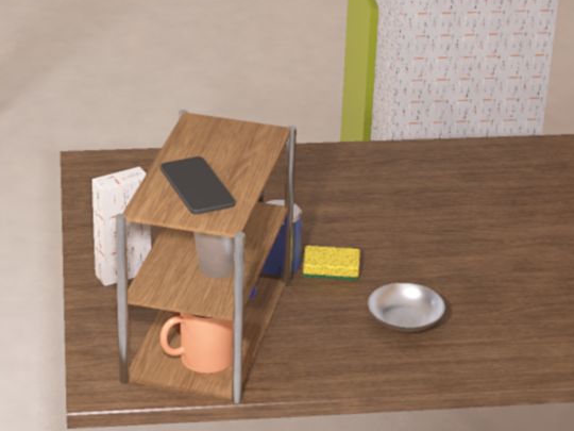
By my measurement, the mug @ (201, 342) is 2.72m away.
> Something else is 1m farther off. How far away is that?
3.72m
